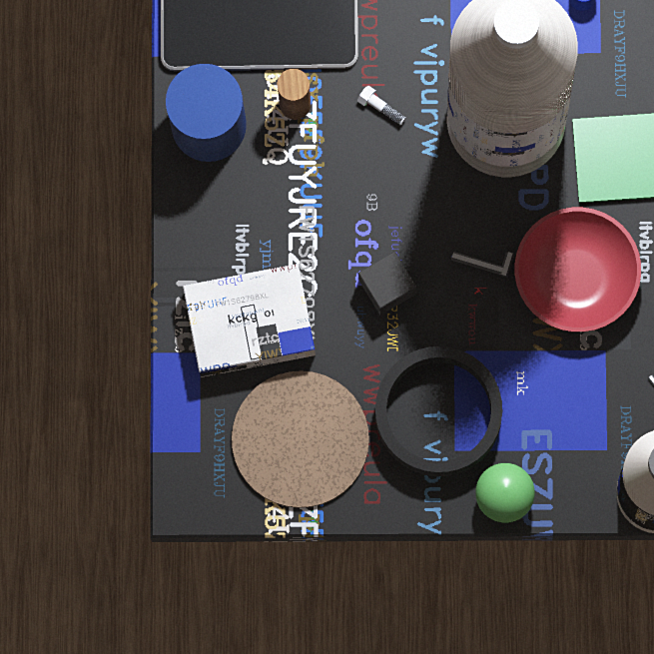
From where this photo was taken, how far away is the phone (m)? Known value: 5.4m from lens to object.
5.4m
